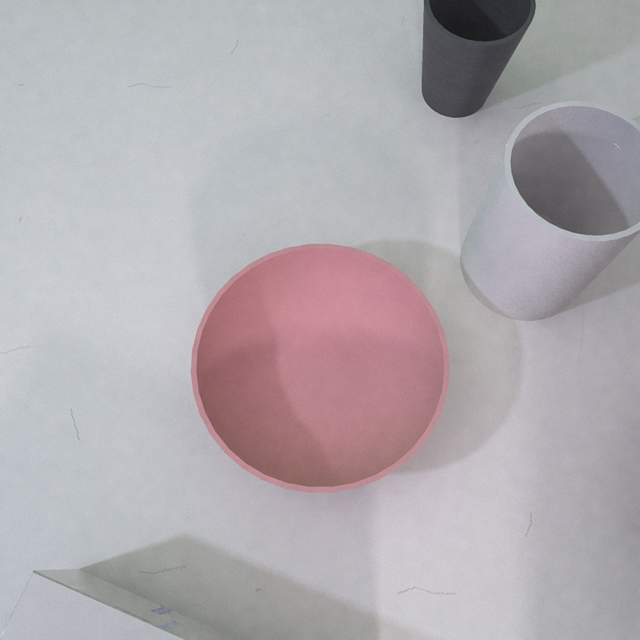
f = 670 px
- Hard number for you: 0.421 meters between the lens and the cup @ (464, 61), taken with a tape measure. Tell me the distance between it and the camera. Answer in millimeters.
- From what you told me, 421 mm.
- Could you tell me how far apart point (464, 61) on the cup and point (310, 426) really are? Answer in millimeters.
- 246 mm
